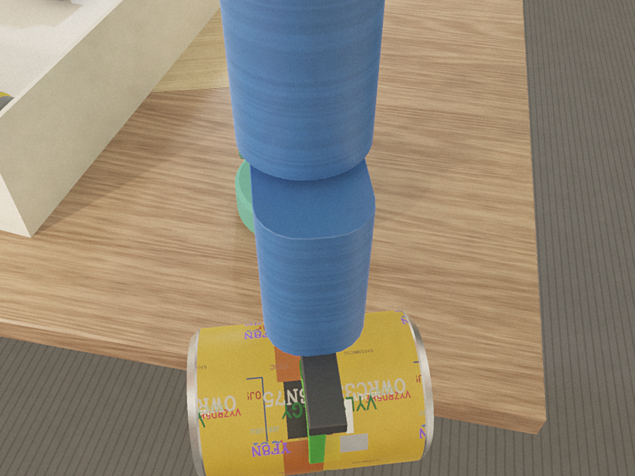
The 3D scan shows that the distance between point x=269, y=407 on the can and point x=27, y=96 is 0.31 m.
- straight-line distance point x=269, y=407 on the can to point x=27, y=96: 0.31 m
